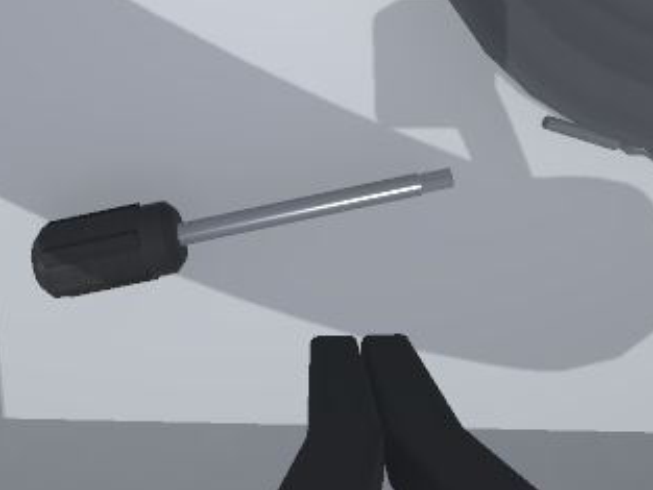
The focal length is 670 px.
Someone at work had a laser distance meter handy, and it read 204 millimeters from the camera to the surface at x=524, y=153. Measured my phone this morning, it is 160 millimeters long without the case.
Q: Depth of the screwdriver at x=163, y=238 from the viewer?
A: The depth is 181 millimeters.
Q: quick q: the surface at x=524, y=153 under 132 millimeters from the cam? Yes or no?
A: no
